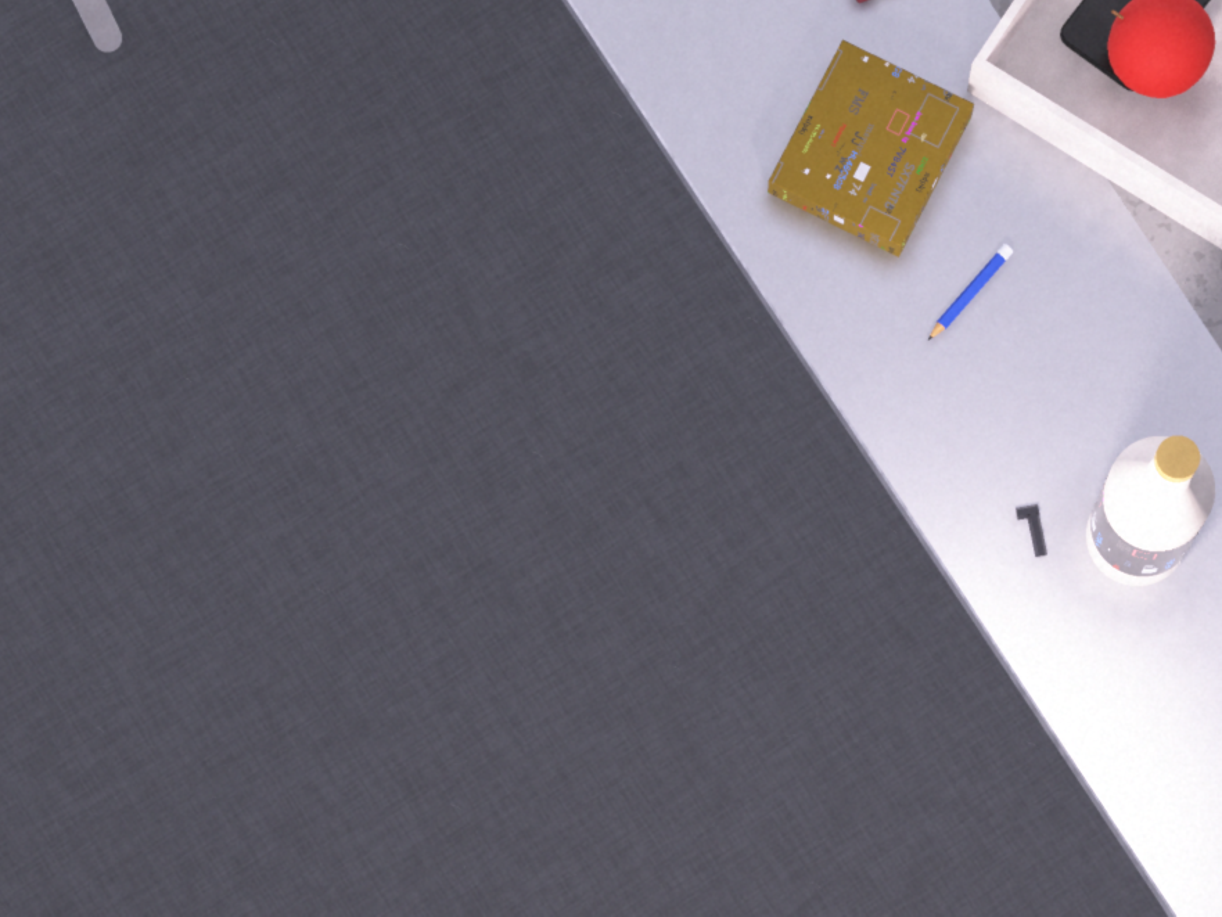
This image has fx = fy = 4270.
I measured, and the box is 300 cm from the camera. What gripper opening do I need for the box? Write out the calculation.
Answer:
Depth = 300.0 cm (given)
Edge pixels: (804, 115), (937, 181)
Size in the image = sqrt((937 - 804)^2 + (181 - 115)^2) = 148 px
Real size = depth * size in the image / focal length = 300.0 * 148 / 4270 = 10.4 cm
